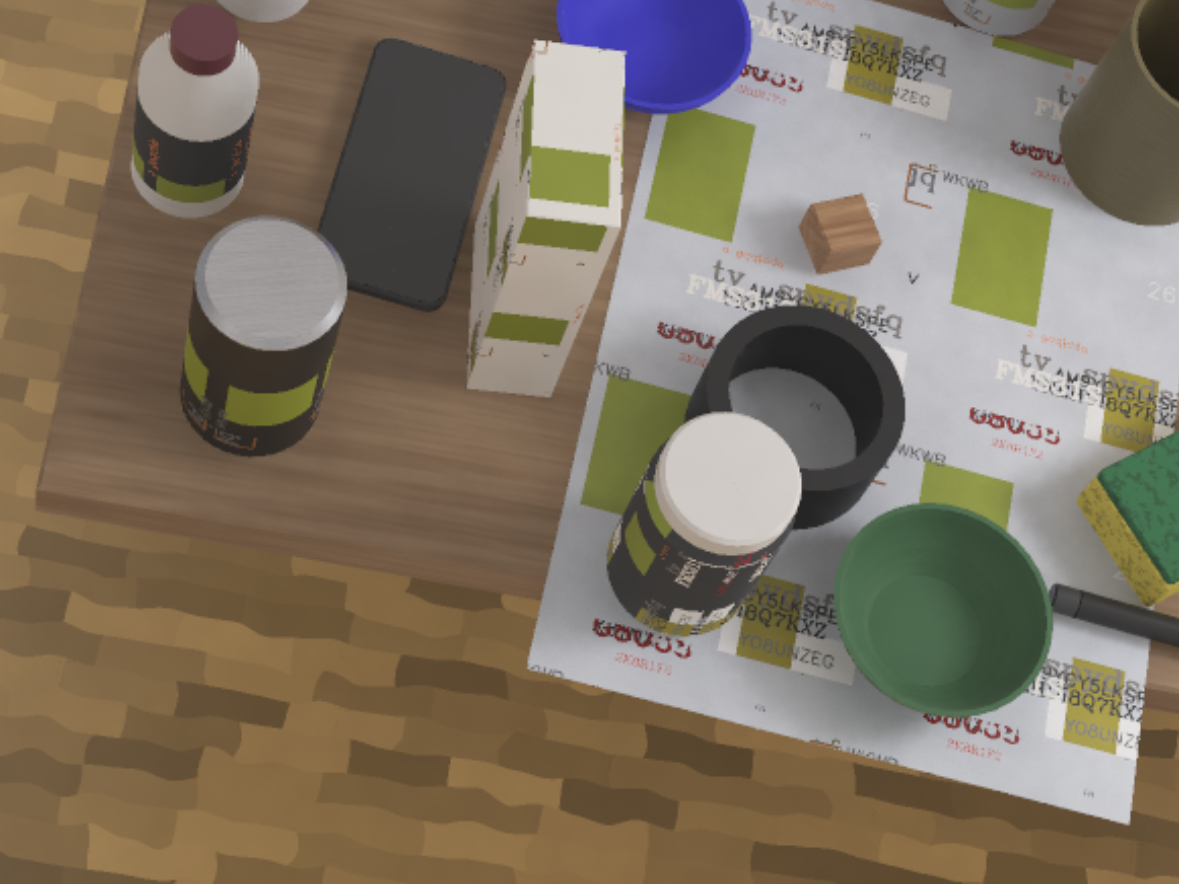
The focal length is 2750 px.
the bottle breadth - 5.3cm
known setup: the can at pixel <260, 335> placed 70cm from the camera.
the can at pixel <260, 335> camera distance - 70cm
